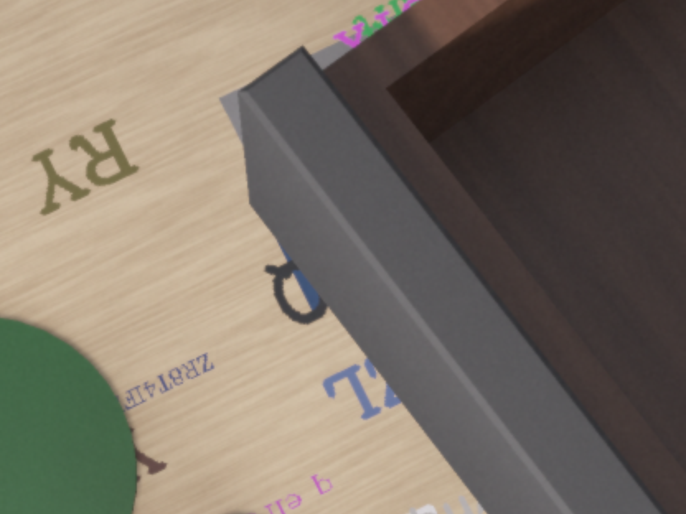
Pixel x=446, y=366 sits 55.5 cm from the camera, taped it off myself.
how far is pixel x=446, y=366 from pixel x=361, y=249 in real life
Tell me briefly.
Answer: 2.7 cm
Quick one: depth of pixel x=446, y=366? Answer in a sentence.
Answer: The camera is 55.5 cm from pixel x=446, y=366.
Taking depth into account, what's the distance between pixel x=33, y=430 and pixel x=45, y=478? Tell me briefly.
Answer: 1.9 cm
